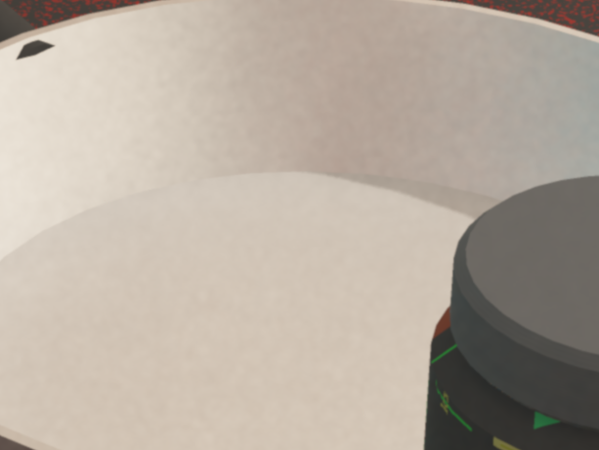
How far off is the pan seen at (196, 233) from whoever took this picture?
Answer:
0.752 meters.
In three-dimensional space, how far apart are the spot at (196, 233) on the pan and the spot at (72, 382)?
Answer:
0.077 meters.
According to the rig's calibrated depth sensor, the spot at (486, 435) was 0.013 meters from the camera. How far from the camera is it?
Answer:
I think there's been a mix-up: it looks like 0.493 meters, not 0.013 meters.
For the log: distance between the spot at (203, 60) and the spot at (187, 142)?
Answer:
0.023 meters.
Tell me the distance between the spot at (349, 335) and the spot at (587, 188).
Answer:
0.193 meters.
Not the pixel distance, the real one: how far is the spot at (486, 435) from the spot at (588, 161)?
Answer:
0.276 meters.
